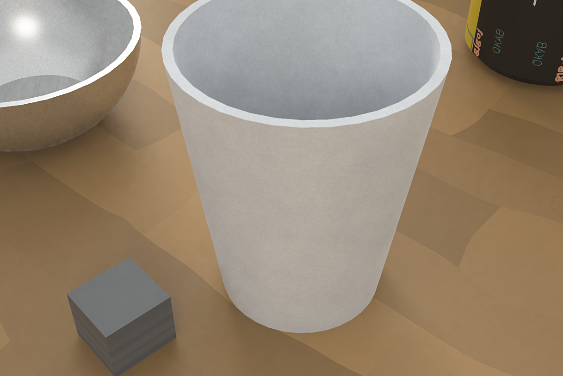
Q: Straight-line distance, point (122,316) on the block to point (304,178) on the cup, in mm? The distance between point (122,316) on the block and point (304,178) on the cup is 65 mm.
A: 65 mm.
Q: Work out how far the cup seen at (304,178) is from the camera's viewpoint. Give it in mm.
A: Roughly 162 mm.
